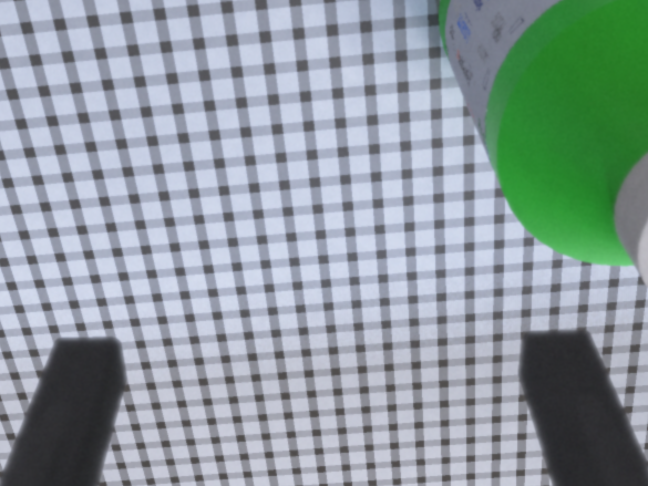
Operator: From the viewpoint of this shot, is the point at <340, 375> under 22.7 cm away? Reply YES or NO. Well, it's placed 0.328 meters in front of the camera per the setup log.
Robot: NO
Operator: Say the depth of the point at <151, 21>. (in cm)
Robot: 25.6 cm
